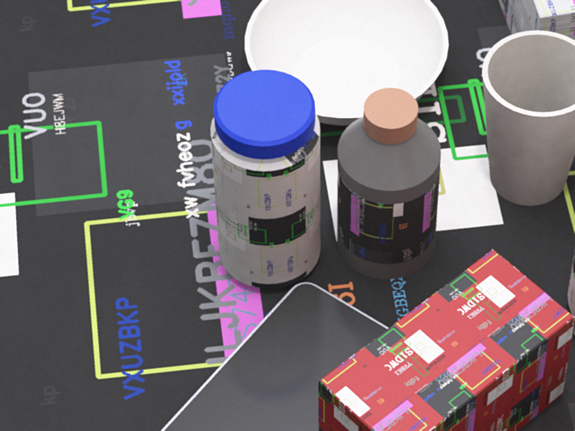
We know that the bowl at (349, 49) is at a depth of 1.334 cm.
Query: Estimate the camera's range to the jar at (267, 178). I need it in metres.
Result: 1.136m
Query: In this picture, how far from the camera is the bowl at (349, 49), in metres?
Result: 1.334 cm can't be right. It looks like about 1.334m.
